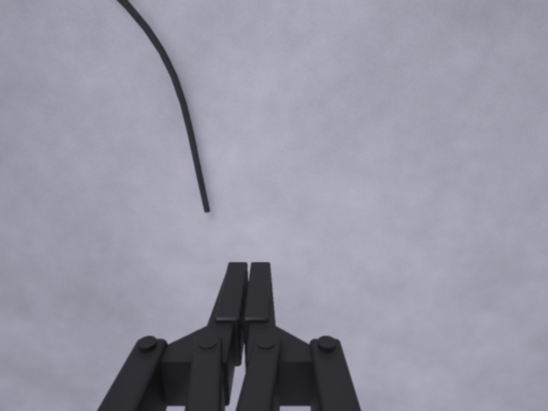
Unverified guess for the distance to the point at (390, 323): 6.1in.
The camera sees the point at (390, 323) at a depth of 9.6in.
